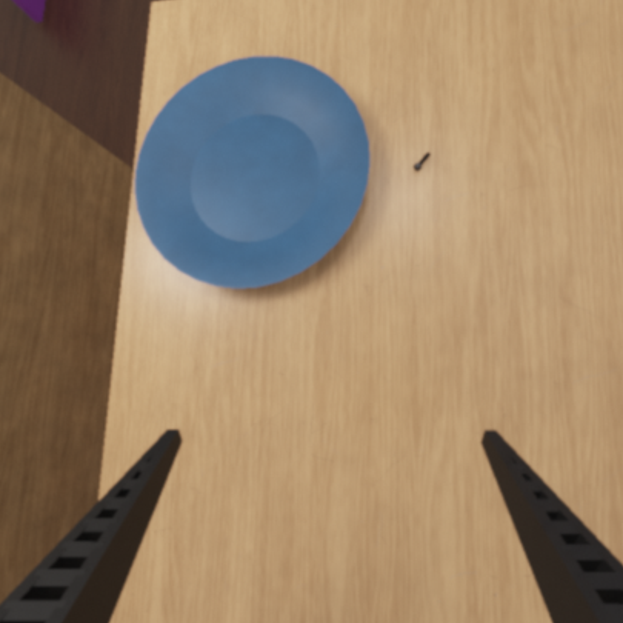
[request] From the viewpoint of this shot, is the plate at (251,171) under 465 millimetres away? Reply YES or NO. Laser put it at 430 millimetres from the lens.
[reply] YES
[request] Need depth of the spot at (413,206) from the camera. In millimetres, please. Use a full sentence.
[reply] The spot at (413,206) has a depth from the camera of 387 millimetres.
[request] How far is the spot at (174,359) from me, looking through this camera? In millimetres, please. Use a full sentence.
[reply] Along the camera's viewing axis, the spot at (174,359) is 428 millimetres out.
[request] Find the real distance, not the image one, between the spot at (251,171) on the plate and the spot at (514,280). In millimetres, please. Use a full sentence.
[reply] Going straight from the spot at (251,171) on the plate to the spot at (514,280) covers 340 millimetres.
